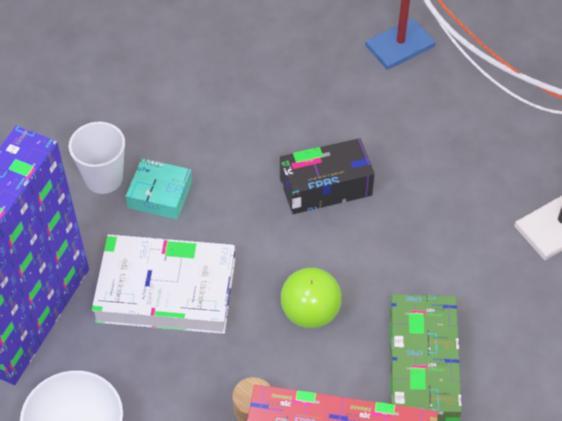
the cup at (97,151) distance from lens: 180 centimeters
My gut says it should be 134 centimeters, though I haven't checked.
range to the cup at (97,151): 180 centimeters
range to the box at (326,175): 175 centimeters
